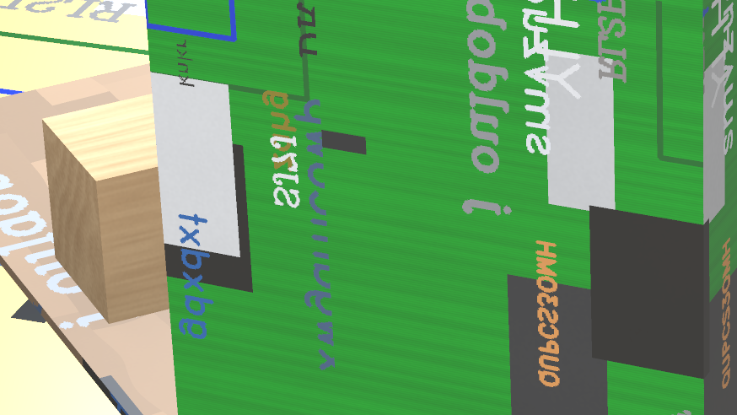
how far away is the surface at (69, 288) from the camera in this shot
about 770 mm
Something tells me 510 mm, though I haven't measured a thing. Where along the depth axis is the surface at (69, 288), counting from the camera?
about 770 mm
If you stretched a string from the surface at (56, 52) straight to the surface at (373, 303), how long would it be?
about 309 mm
